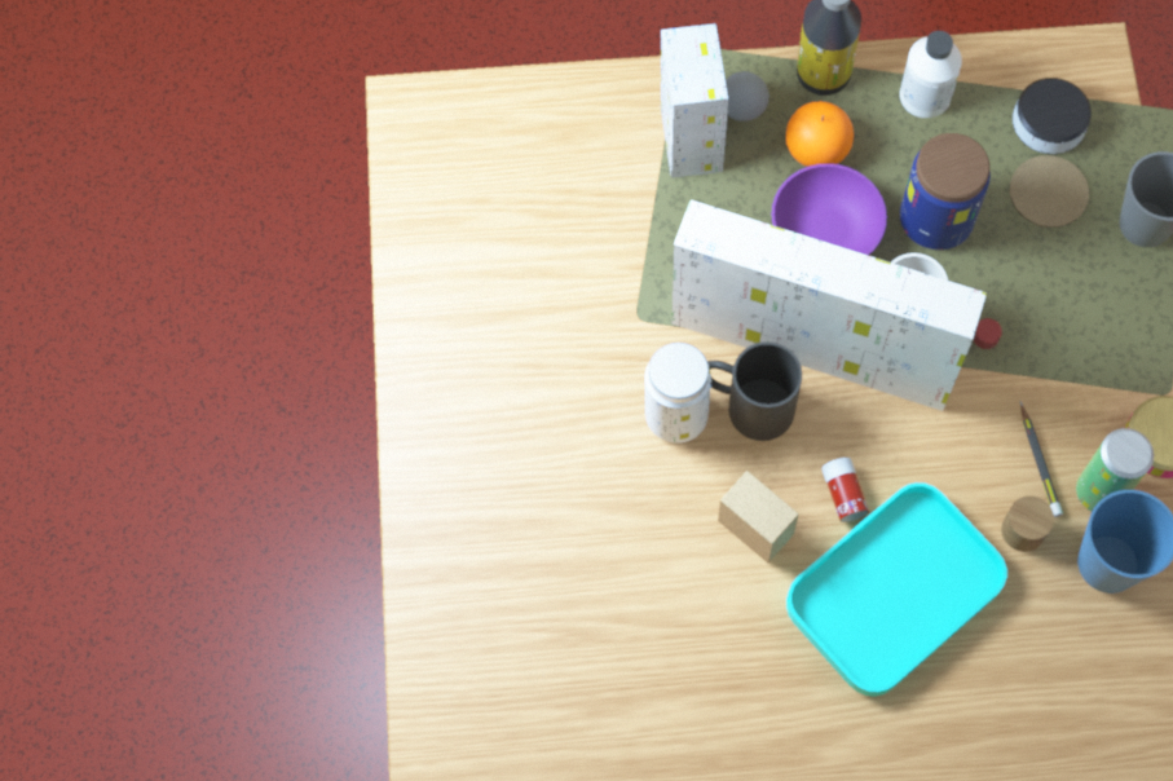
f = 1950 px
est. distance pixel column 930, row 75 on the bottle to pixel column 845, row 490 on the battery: 0.48 m
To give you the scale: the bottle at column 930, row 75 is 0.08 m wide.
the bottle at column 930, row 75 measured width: 0.08 m
